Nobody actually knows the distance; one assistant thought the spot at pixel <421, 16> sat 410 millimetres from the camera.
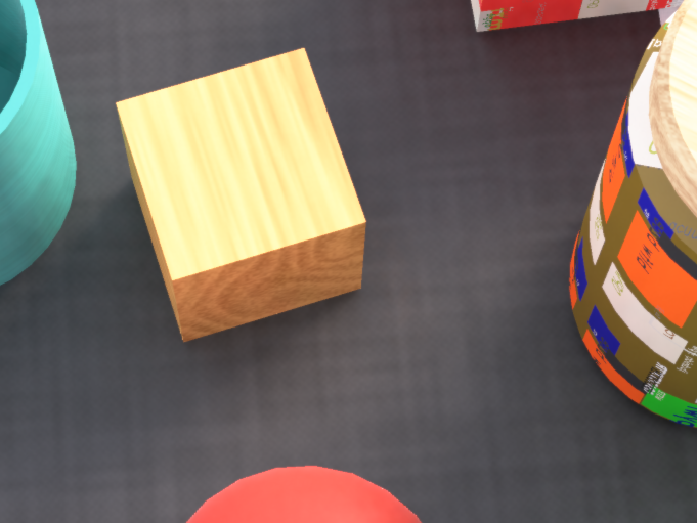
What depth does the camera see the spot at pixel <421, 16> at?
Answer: roughly 539 millimetres
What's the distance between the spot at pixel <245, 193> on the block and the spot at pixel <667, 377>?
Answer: roughly 106 millimetres
